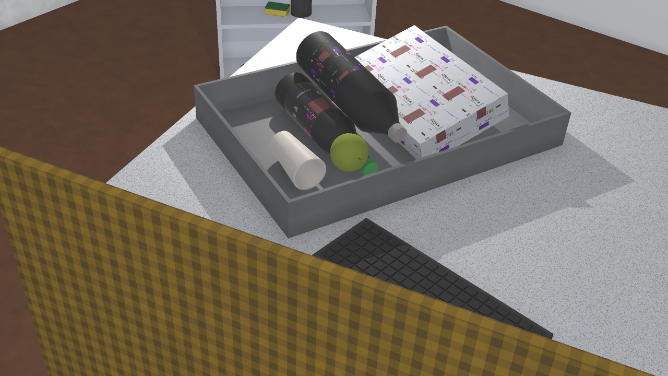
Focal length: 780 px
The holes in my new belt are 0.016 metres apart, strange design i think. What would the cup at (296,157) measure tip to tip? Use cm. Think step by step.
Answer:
Depth ≈ 138.7 cm
Edge pixels: (273, 137), (318, 183)
Apparent size = √((318 - 273)² + (183 - 137)²) = 64 px
Real size = depth · apparent size / focal length = 138.7 · 64 / 780 = 11.4 cm
